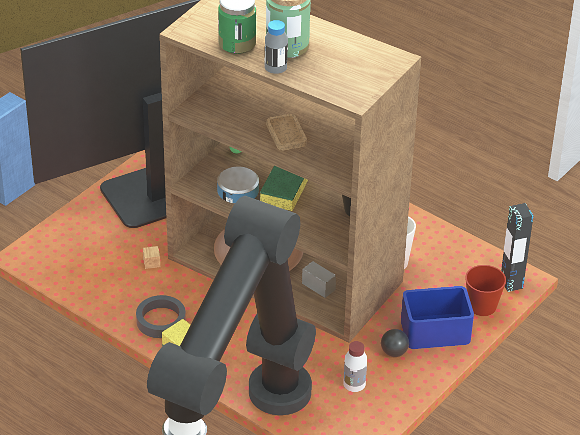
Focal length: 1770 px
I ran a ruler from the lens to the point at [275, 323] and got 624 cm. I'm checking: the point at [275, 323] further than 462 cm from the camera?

Yes

